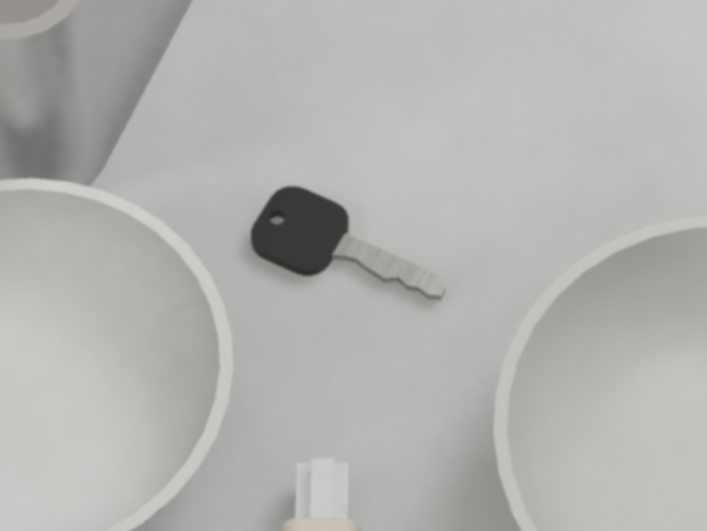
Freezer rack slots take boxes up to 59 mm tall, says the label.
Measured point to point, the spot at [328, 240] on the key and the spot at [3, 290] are 79 mm apart.
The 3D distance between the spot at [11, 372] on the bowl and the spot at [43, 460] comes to 24 mm.
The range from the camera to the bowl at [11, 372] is 542 mm.
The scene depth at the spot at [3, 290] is 552 mm.
